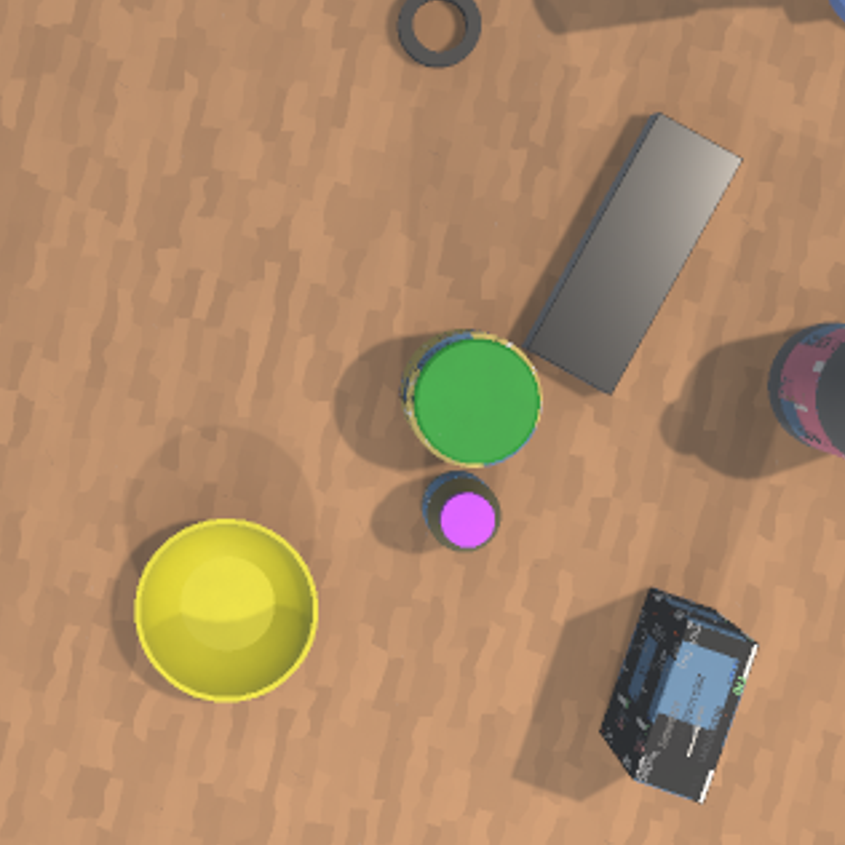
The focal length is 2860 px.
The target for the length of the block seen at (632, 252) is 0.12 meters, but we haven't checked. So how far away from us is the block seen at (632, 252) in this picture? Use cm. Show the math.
True size ≈ 15.4 cm
Edge pixels: (567, 369), (697, 135)
Size in pixels = sqrt((697 - 567)^2 + (369 - 135)^2) = 268 px
Depth = focal length * true size / size in pixels = 2860 * 15.4 / 268 = 164.3 cm
